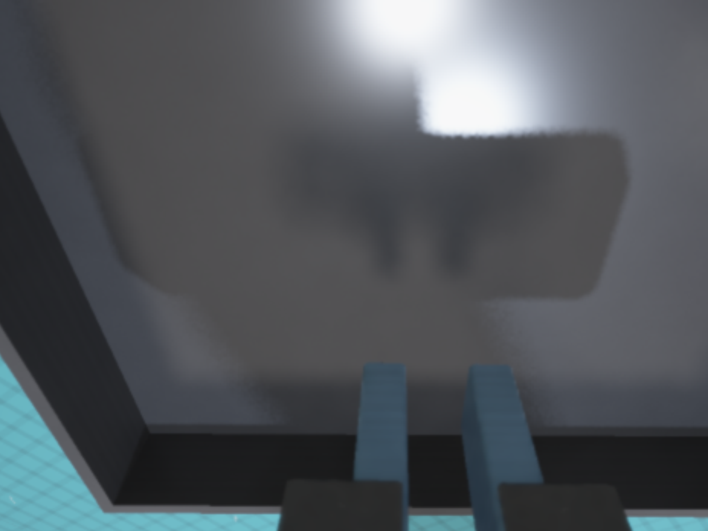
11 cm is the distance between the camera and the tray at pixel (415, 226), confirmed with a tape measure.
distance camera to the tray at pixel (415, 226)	11 cm
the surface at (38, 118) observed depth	10.3 cm
